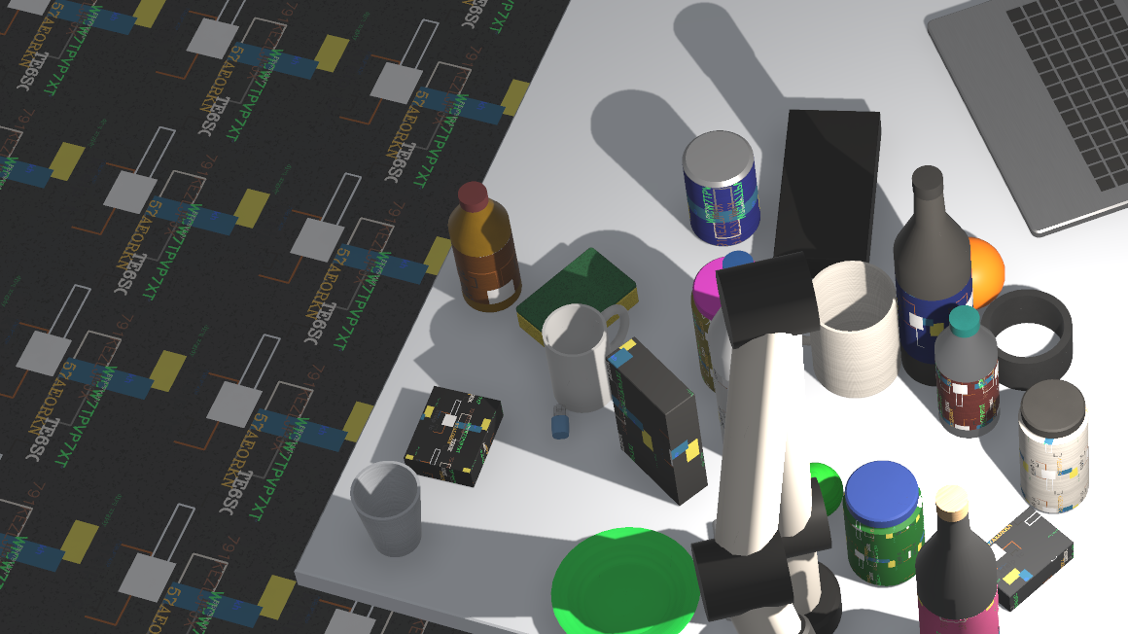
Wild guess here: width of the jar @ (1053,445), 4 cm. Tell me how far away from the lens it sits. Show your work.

True size ~ 6.7 cm
Endpoints: (1019, 446), (1088, 446)
Size in pixels = 1088 - 1019 = 69 px
Focal length ~ 4300 px
Depth = focal length * true size / size in pixels = 4300 * 6.7 / 69 = 417.5 cm
